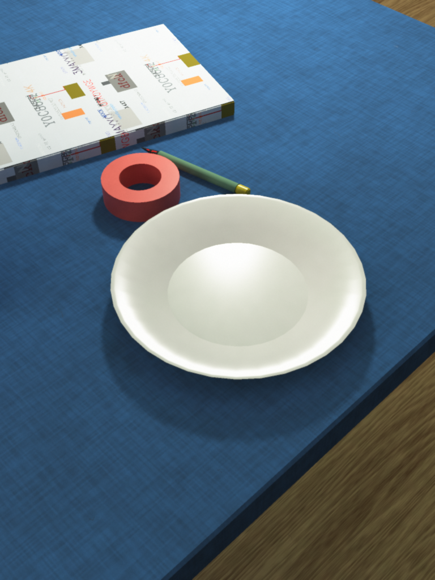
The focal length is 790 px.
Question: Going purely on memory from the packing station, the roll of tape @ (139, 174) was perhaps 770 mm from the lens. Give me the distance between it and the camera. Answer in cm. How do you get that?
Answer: Physical size ≈ 5.7 cm
Edges: (102, 187), (179, 187)
Size in the image = 179 - 102 = 77 px
Depth = focal length * physical size / size in the image = 790 * 5.7 / 77 = 58.5 cm
